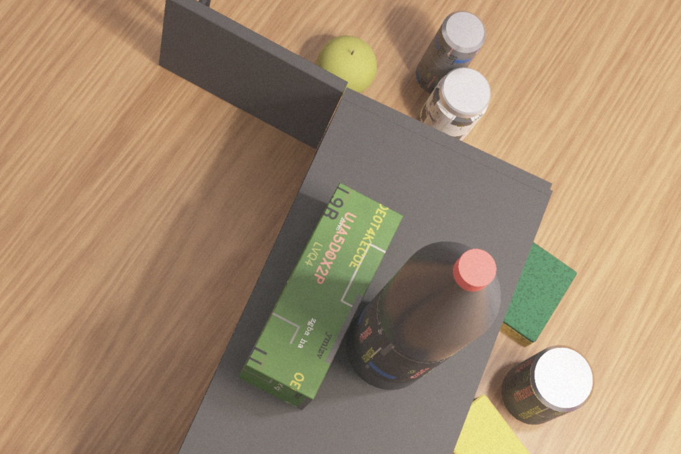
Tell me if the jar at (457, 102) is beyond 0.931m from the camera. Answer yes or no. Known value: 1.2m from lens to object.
yes
